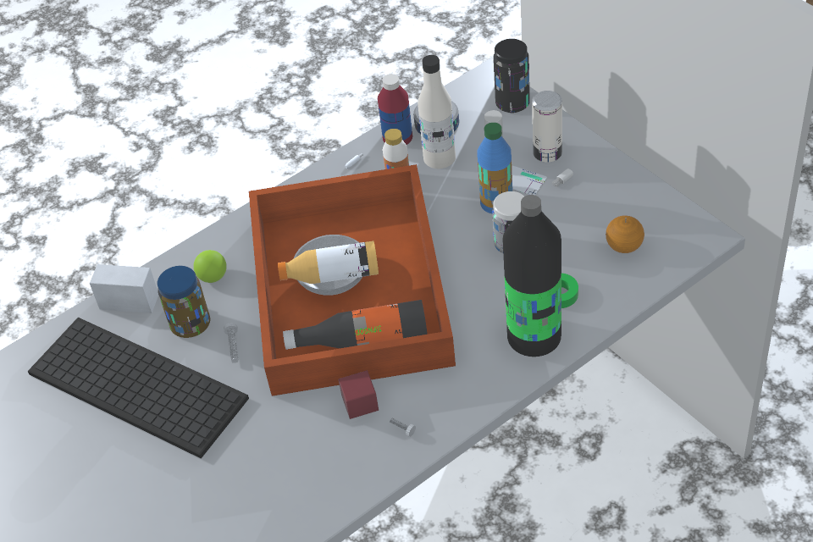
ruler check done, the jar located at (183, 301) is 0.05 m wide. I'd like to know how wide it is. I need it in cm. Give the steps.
Physical span = 5.0 cm (as stated)
No estimate is needed, so the answer is 5.0 cm.
